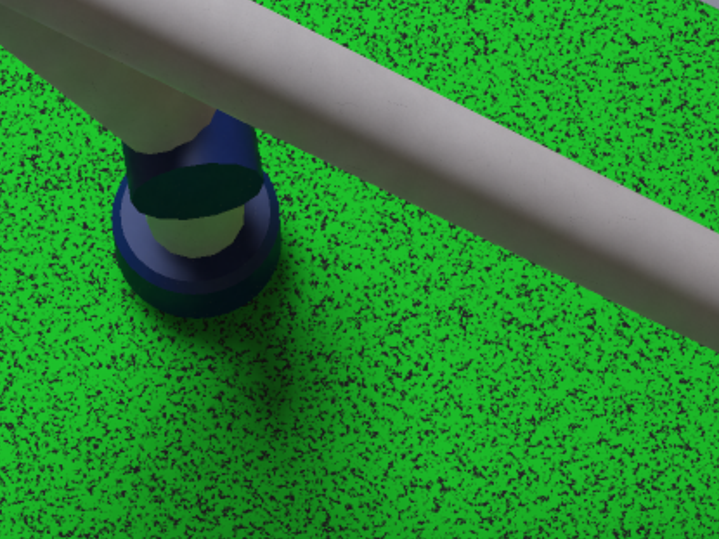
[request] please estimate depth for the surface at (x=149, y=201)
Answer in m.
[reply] 2.02
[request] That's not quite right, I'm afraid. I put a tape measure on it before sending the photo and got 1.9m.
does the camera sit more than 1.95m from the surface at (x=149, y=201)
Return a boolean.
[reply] false
